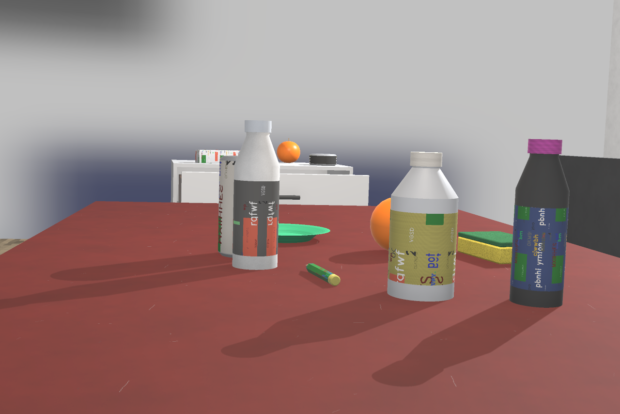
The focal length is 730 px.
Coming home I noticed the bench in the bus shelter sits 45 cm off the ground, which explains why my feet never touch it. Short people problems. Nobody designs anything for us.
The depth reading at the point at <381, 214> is 94 cm.
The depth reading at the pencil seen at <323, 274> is 76 cm.
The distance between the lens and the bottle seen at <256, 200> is 80 cm.
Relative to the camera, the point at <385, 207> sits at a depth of 94 cm.
